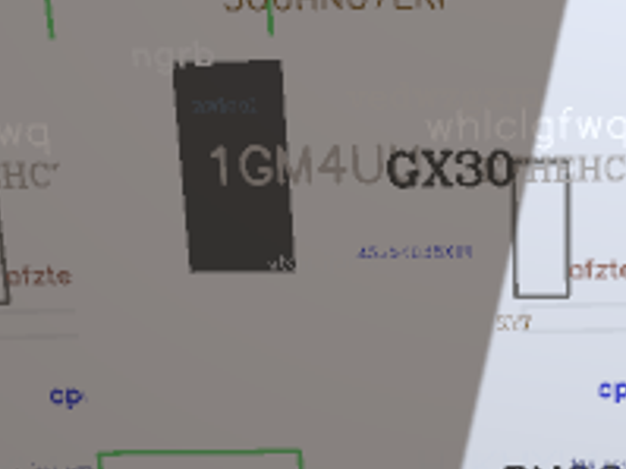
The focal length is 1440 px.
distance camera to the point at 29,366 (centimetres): 24.6
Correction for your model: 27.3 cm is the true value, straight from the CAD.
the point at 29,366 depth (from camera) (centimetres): 27.3
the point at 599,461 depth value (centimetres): 26.2
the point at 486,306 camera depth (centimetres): 25.6
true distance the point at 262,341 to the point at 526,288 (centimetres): 4.9
